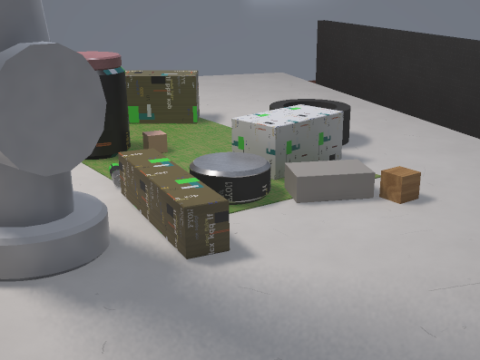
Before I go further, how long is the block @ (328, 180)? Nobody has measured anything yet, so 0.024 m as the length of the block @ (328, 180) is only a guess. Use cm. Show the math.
Depth ≈ 66.0 cm
Edges: (285, 183), (373, 178)
Span in the image = √((373 - 285)² + (183 - 178)²) = 88 px
Focal length ≈ 630 px
Real span = depth × span in the image / focal length = 66.0 × 88 / 630 = 9.2 cm
